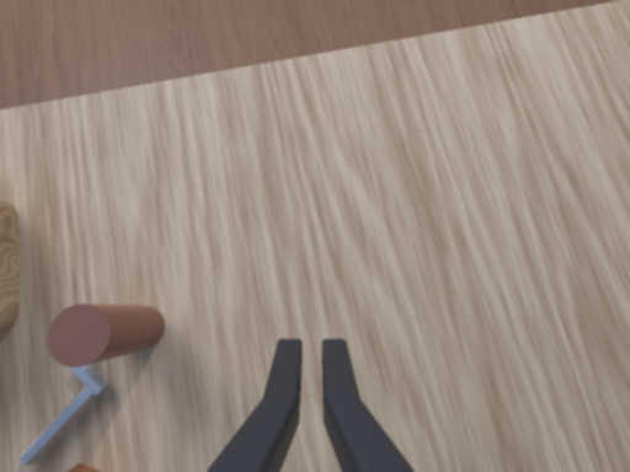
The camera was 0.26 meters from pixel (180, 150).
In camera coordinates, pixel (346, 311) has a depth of 0.24 meters.
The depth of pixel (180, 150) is 0.26 meters.
